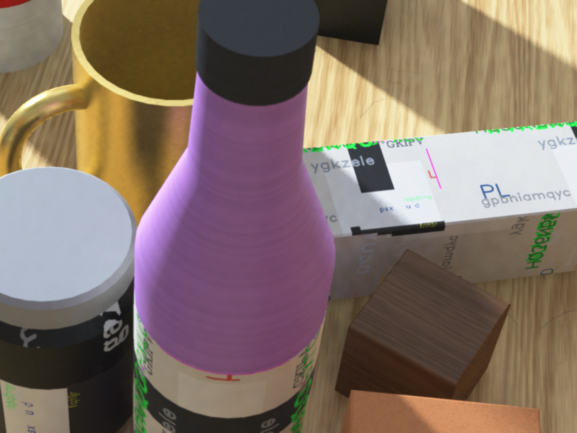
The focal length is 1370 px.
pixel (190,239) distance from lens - 38 centimetres
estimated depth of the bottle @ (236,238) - 37 centimetres
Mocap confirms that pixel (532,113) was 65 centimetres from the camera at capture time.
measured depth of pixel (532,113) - 65 centimetres
